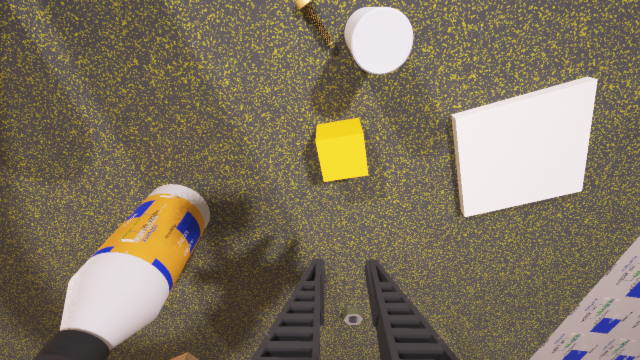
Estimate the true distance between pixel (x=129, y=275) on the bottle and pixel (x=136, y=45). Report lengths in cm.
15.3 centimeters
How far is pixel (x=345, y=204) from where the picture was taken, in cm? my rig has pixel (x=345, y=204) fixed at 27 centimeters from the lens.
27 centimeters
